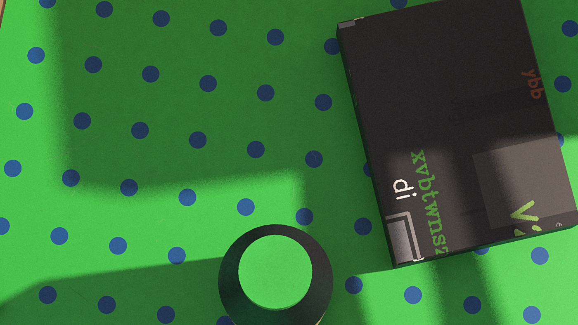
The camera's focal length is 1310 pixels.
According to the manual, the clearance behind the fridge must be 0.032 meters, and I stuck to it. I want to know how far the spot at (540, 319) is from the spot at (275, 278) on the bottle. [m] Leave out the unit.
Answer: 0.21
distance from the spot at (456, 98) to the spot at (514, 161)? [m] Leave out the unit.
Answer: 0.044
